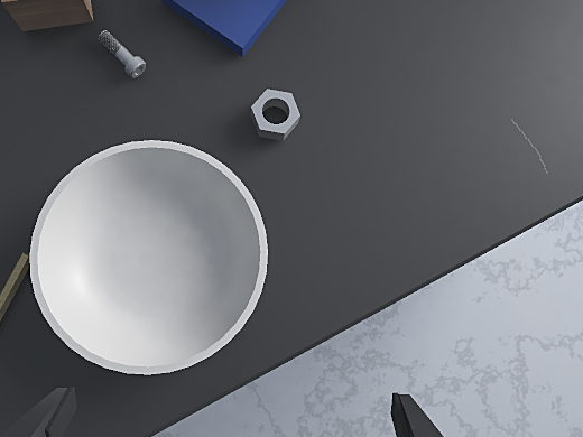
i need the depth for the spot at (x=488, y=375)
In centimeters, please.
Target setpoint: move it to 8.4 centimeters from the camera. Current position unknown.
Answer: 107.4
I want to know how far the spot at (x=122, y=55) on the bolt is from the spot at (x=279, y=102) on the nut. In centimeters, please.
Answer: 7.4
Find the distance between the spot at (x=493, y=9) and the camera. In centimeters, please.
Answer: 28.7
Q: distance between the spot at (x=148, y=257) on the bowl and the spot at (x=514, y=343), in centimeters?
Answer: 99.2
